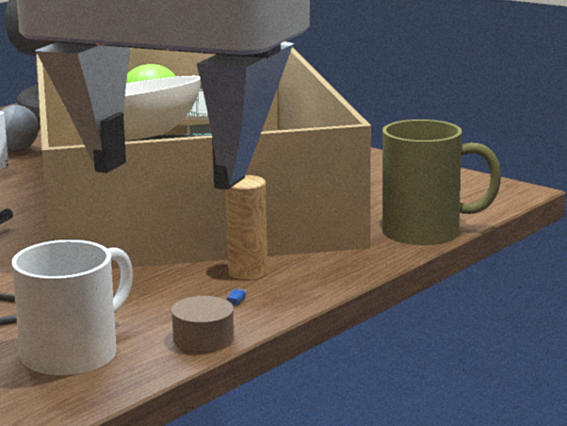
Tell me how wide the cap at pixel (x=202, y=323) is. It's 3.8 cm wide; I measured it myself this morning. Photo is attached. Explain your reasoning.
Real size = 3.8 cm (your figure)
Answer: 3.8 cm
